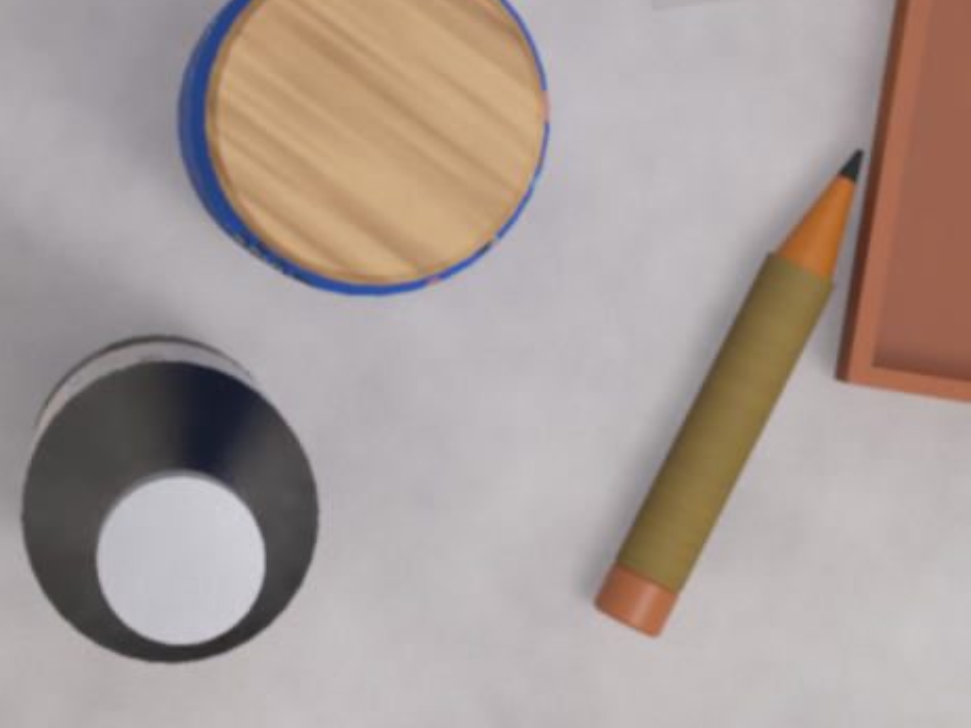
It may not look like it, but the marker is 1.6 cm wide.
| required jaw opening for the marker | 1.6 cm. |
